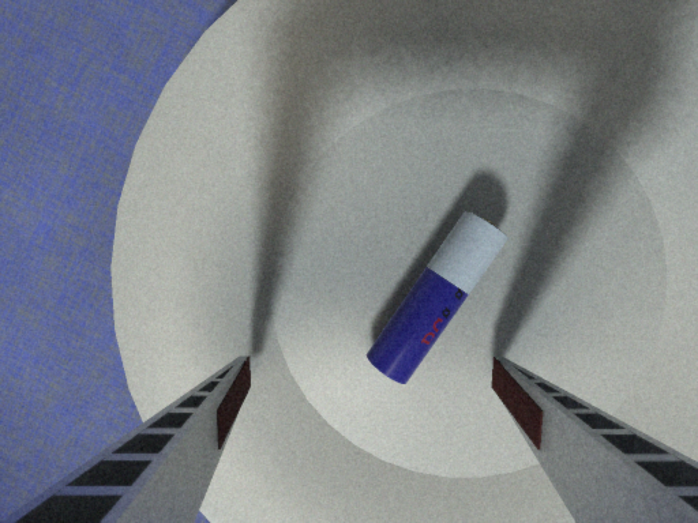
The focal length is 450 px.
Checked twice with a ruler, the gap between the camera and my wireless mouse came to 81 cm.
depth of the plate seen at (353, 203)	17.2 cm
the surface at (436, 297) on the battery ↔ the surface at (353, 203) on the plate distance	4.8 cm
